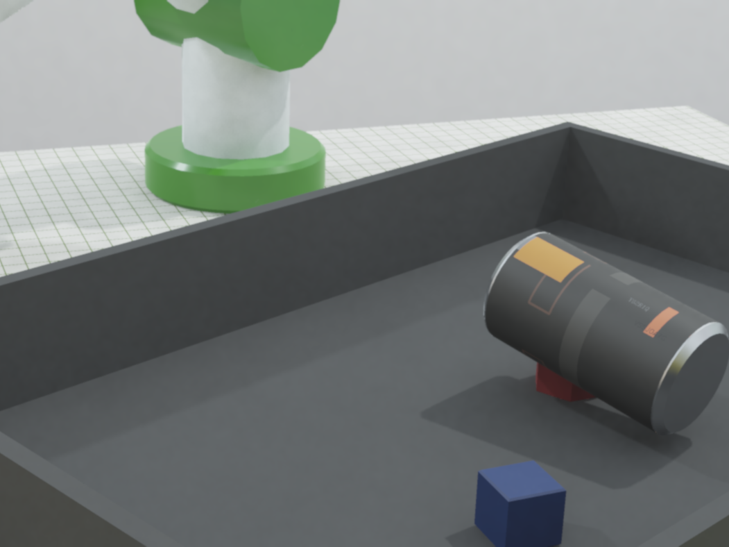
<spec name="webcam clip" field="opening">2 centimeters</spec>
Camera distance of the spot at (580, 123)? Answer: roughly 141.8 centimeters
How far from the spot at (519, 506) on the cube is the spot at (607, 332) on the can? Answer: roughly 13.2 centimeters
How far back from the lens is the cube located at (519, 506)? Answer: roughly 69.8 centimeters
